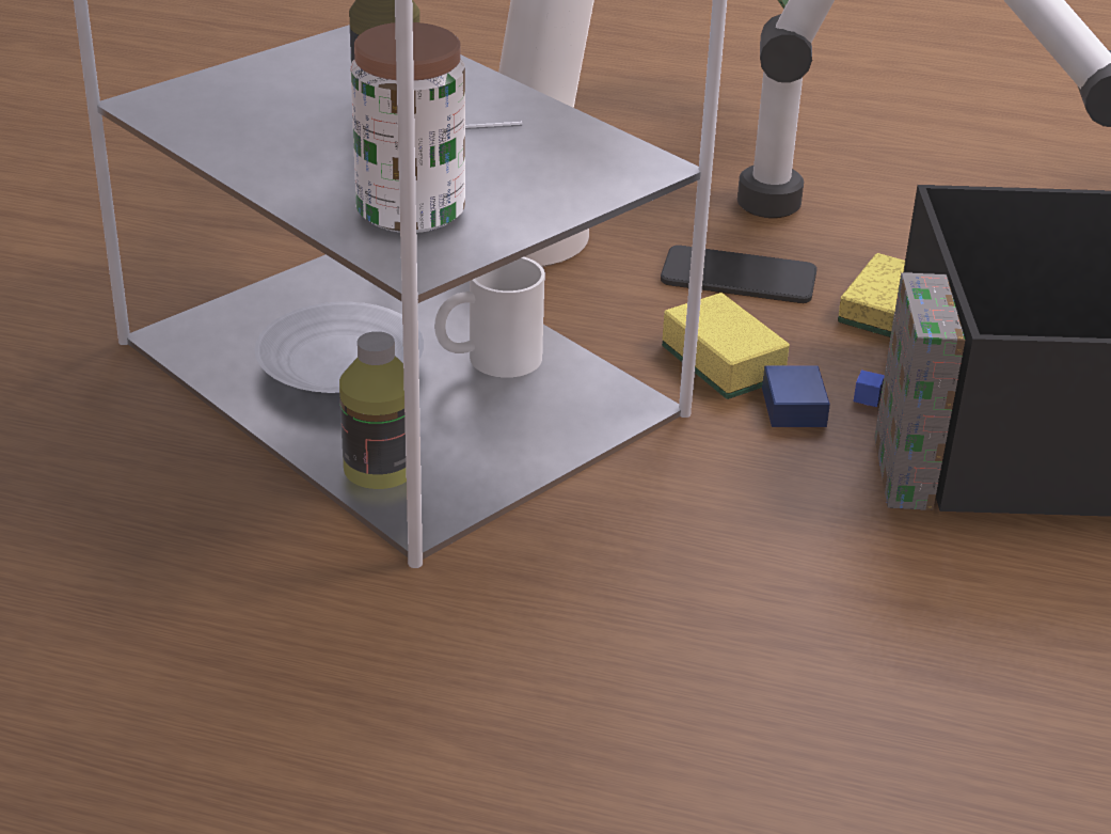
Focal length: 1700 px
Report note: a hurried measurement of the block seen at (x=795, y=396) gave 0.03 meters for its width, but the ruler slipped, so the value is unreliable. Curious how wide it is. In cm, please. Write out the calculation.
Distance ≈ 150.1 cm
Edges: (764, 396), (827, 396)
Apparent size = 827 − 764 = 63 px
Physical size = distance × apparent size ÷ focal length = 150.1 × 63 ÷ 1700 = 5.6 cm
